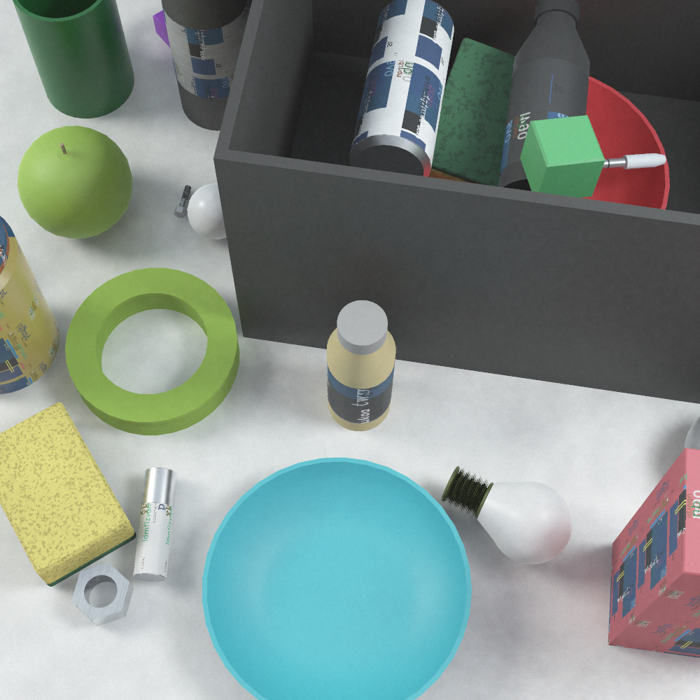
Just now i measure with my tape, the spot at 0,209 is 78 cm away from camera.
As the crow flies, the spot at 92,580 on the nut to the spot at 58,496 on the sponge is 5 cm.
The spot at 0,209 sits 78 cm from the camera.
